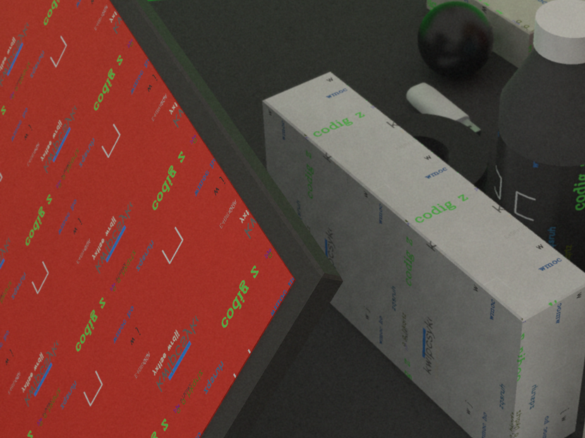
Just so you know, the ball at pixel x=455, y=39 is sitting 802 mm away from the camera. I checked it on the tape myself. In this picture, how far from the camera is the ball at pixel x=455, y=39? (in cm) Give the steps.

Distance from the camera ≈ 80.2 cm (from the question)
There's nothing to calculate: the depth is 80.2 cm.
